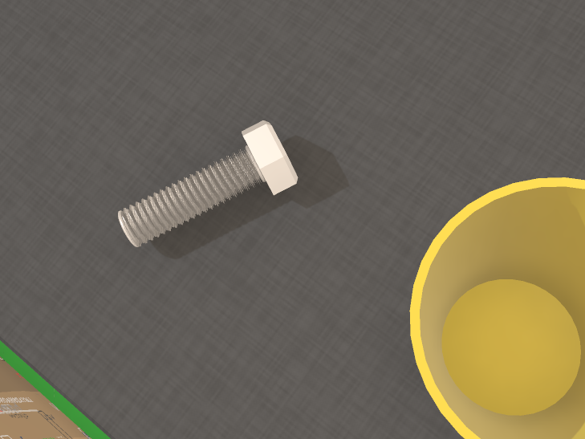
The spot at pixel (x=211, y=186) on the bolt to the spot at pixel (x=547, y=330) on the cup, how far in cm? I get 16.2 centimetres.
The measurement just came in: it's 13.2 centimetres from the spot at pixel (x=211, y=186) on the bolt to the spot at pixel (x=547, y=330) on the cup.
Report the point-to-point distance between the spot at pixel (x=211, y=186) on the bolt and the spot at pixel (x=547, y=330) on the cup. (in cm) 13.2 centimetres
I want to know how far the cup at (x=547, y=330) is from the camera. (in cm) The camera is 25.9 centimetres from the cup at (x=547, y=330).
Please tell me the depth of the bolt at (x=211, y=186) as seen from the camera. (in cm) Depth: 27.2 centimetres.
